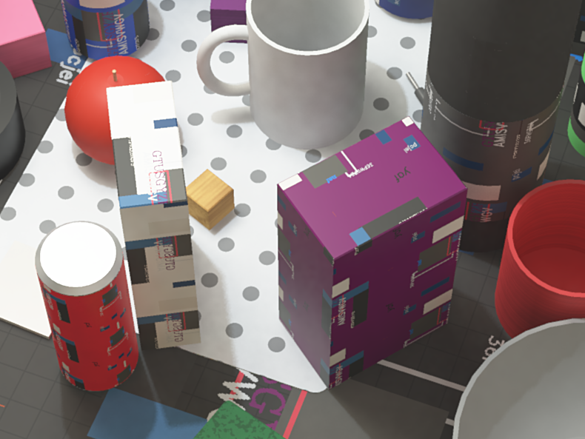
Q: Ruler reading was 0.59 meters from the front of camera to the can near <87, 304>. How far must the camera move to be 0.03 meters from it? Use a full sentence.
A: That comes to 0.56 meters.
